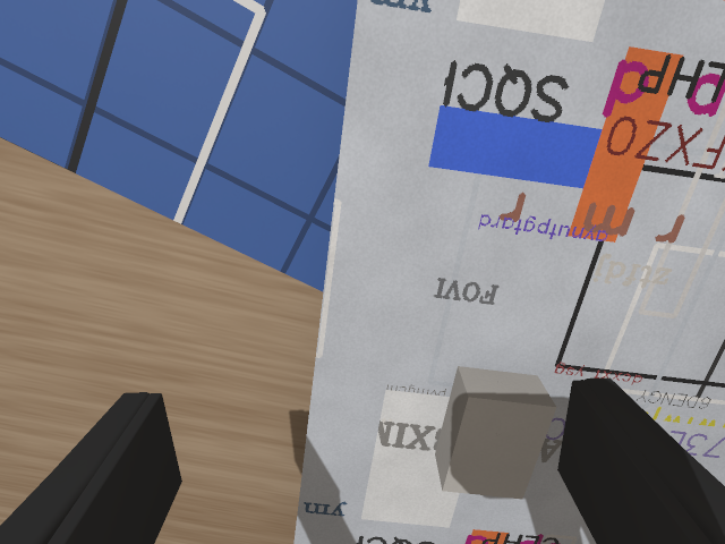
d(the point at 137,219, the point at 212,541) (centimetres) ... 13.5
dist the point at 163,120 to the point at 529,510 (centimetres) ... 17.3
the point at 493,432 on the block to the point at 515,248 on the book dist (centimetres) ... 5.2
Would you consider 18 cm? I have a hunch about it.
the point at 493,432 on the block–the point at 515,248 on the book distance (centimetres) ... 5.2
